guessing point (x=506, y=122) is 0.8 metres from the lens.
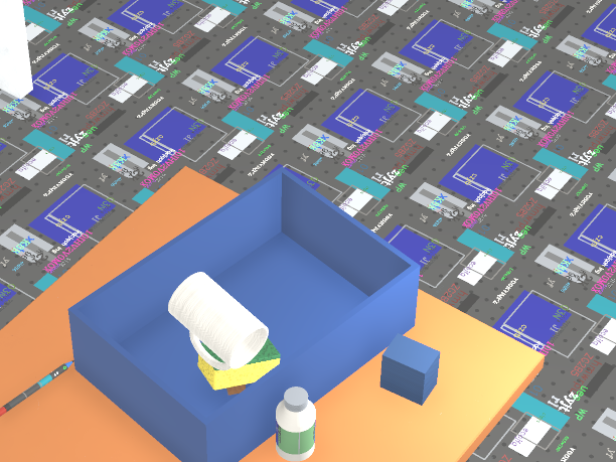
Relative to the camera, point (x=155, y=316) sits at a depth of 2.42 metres.
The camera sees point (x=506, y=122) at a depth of 3.73 metres.
